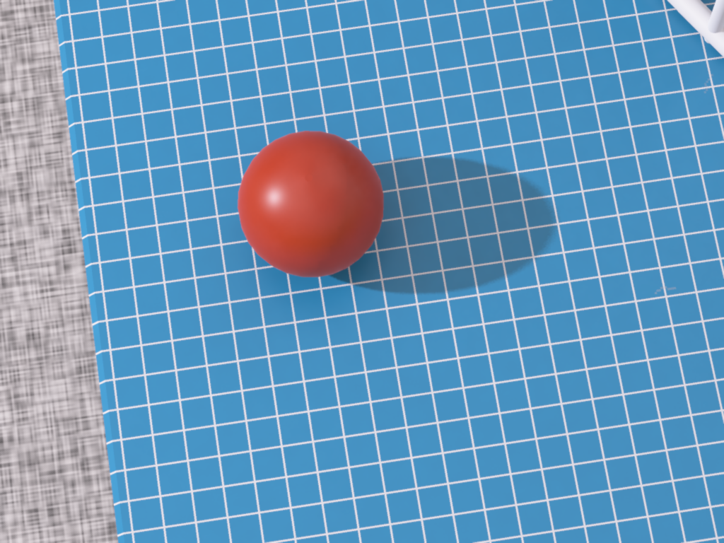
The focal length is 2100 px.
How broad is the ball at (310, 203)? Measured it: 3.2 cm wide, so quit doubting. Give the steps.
Real size ≈ 3.2 cm (as stated)
Answer: 3.2 cm
